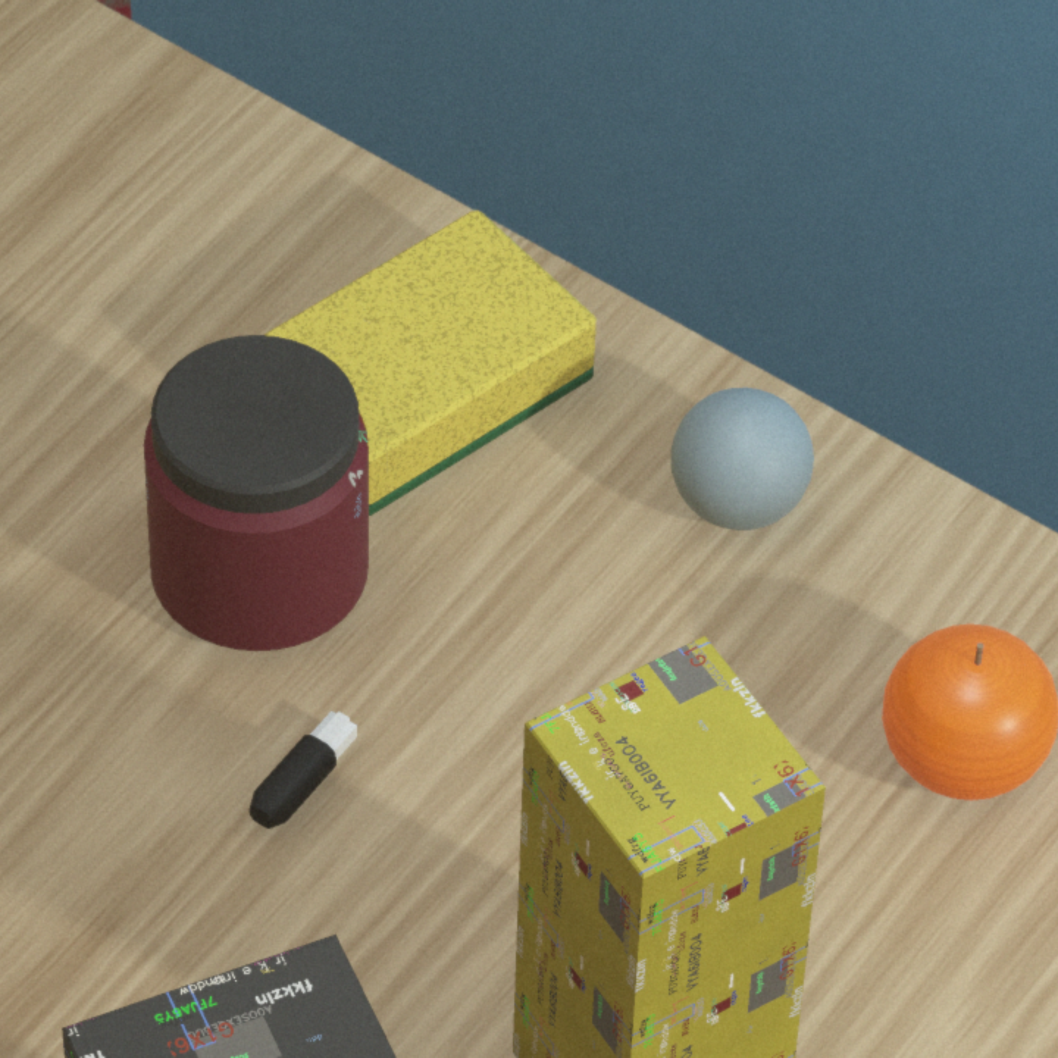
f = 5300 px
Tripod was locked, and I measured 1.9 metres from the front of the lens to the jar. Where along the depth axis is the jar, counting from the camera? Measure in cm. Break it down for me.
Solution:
Distance ~ 190.0 cm (given)
Answer: 190.0 cm
